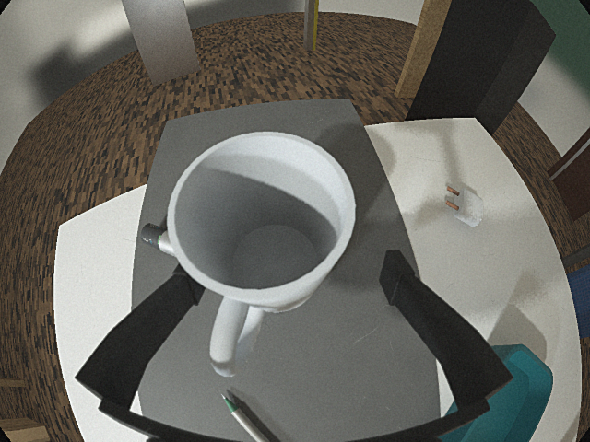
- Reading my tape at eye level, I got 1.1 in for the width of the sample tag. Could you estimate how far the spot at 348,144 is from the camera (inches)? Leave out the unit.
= 8.7
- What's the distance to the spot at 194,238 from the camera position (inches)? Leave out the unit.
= 3.6
